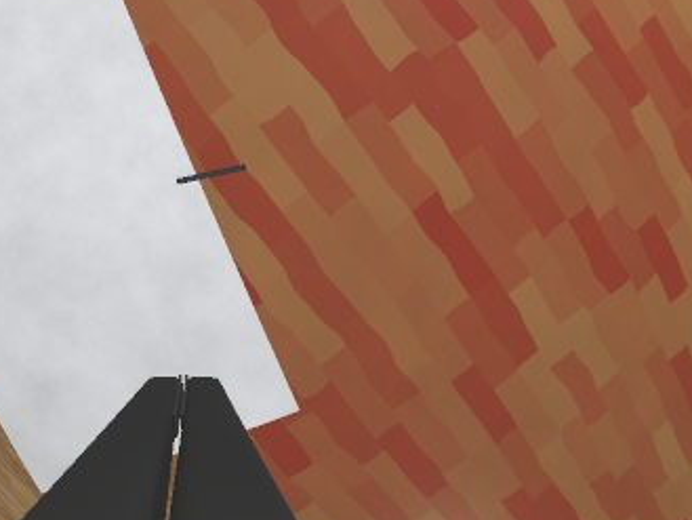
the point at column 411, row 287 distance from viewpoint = 46.1 cm
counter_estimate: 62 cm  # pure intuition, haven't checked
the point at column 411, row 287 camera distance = 46.1 cm
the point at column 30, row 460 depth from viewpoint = 44.6 cm
